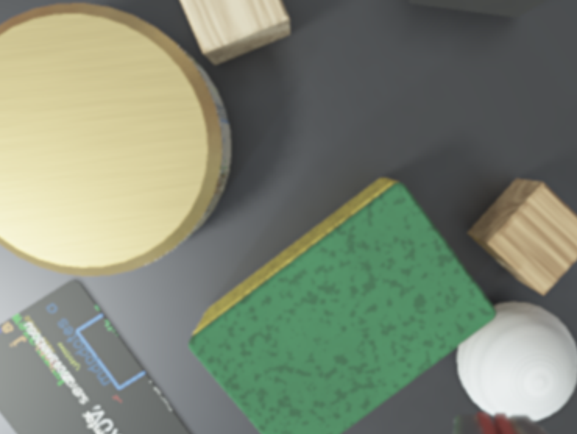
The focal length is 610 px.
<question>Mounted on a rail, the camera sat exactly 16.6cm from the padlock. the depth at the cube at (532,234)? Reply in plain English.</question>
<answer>It's about 20.2cm away.</answer>
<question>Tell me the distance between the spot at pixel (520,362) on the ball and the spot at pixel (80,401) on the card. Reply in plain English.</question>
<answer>Around 16.5cm, point to point.</answer>
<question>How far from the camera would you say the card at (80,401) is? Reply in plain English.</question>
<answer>Approximately 24cm.</answer>
